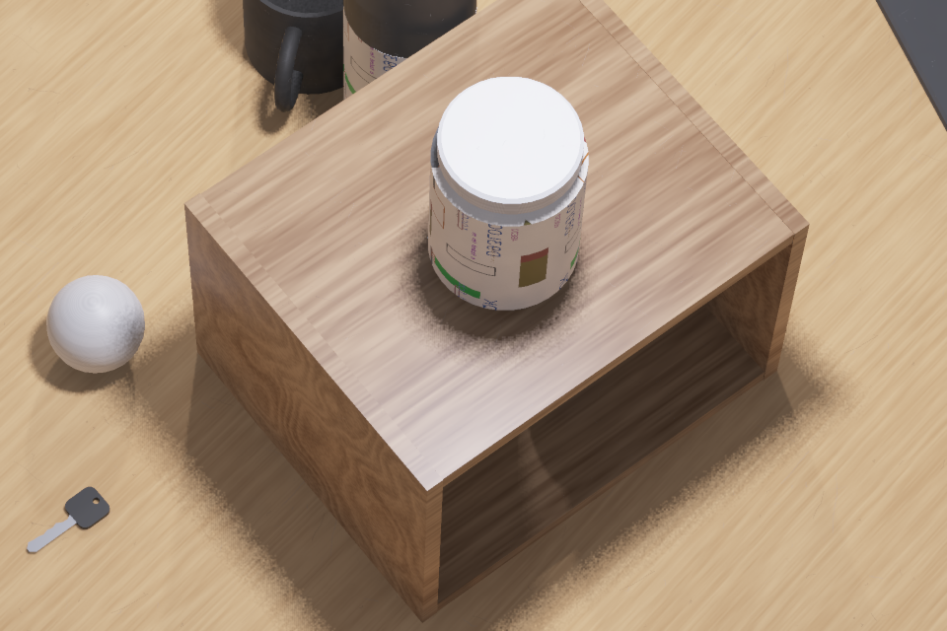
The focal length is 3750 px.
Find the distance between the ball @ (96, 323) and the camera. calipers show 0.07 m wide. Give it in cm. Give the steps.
True span = 7.0 cm, as given
Endpoints: (46, 323), (144, 323)
Span in the image = 144 - 46 = 98 px
Distance from the camera = focal length * true span / span in the image = 3750 * 7.0 / 98 = 267.9 cm
